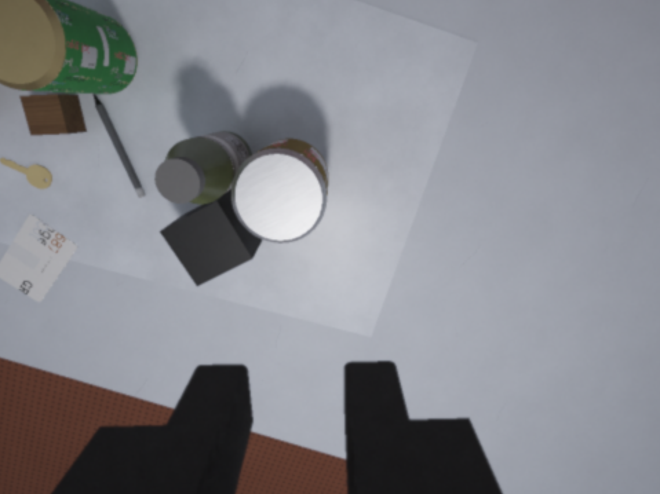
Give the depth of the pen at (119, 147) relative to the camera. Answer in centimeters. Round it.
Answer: 43
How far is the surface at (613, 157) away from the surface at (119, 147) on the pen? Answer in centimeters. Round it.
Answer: 48
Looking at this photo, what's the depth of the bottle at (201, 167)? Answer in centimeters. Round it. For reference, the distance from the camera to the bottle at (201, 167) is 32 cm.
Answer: 32
